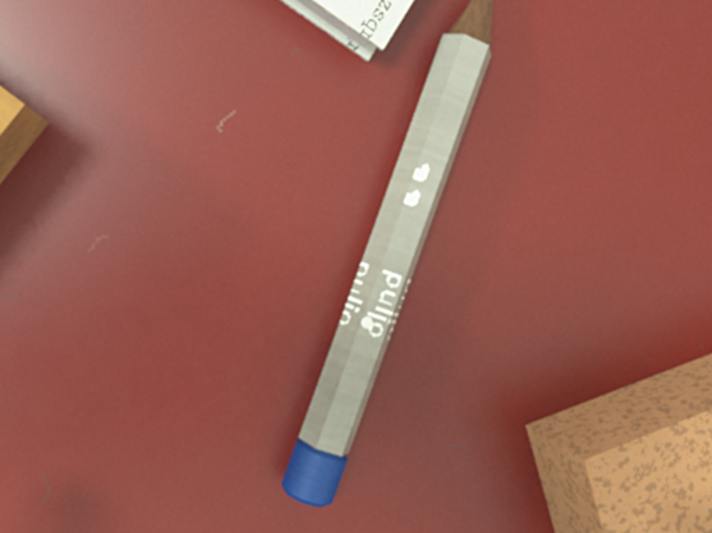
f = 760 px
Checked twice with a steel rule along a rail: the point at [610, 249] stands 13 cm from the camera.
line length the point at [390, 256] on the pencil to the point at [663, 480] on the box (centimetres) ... 5
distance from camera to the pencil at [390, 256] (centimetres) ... 11
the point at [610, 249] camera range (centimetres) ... 13
